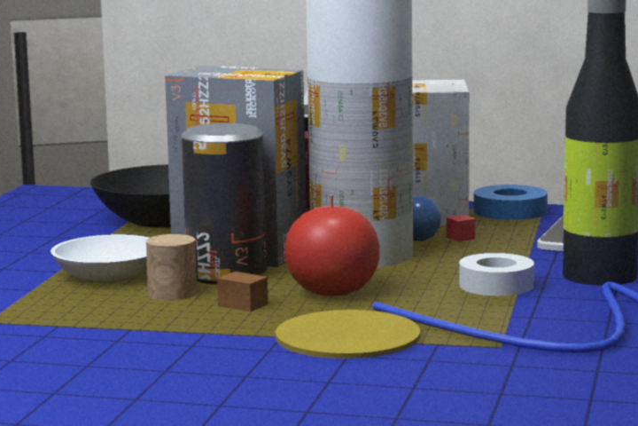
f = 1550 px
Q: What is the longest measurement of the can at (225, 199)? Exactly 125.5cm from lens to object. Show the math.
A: Distance = 125.5 cm (your figure)
Endpoints: (221, 123), (227, 273)
Apparent size = √((227 - 221)² + (273 - 123)²) = 150 px
Physical size = distance × apparent size / focal length = 125.5 × 150 / 1550 = 12.1 cm
